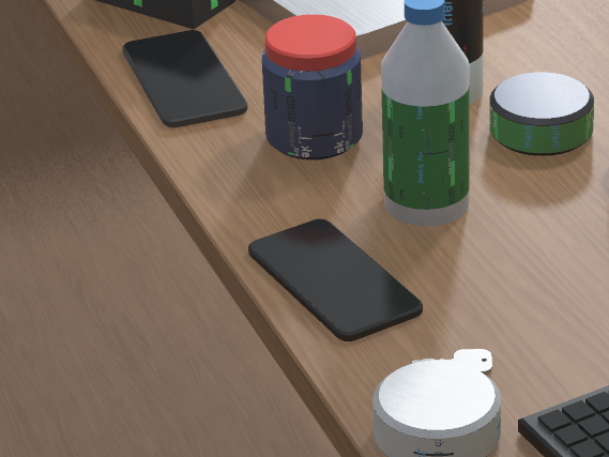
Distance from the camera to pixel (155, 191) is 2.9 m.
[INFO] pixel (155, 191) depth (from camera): 2.9 m.
